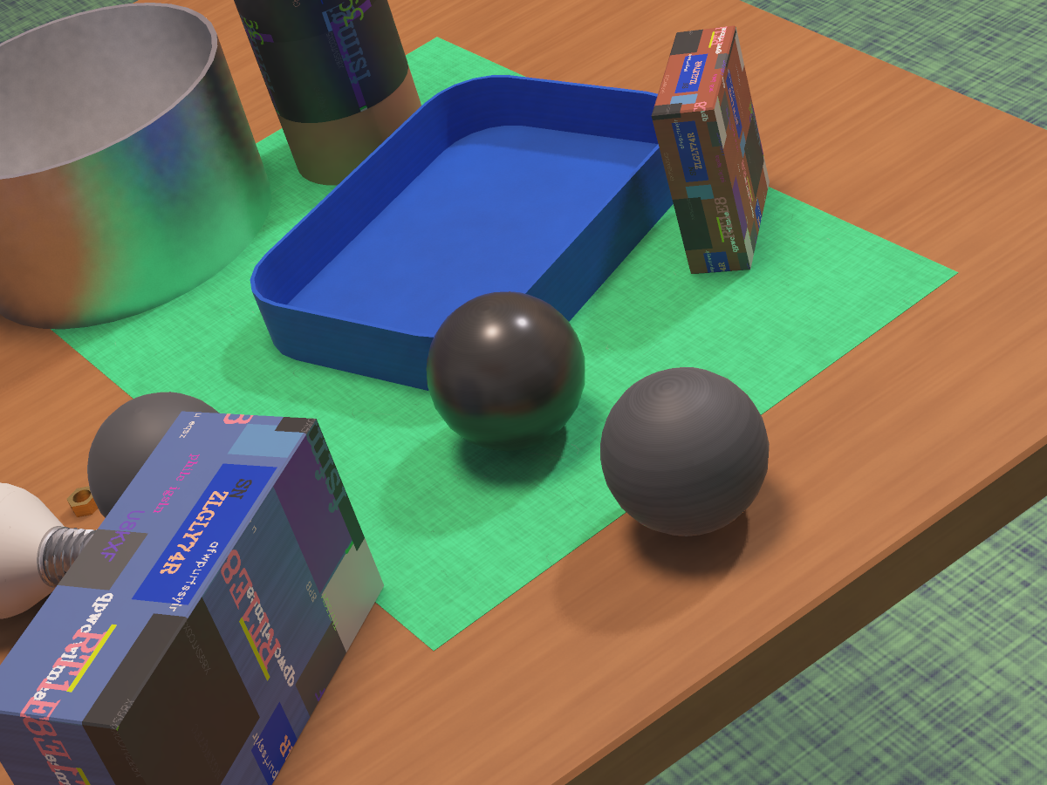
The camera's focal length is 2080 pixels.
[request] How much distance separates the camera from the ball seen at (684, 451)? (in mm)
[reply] 790 mm
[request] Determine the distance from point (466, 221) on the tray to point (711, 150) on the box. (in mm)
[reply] 172 mm
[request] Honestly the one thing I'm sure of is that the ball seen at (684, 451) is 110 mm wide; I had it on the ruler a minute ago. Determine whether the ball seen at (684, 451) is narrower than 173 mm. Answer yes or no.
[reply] yes
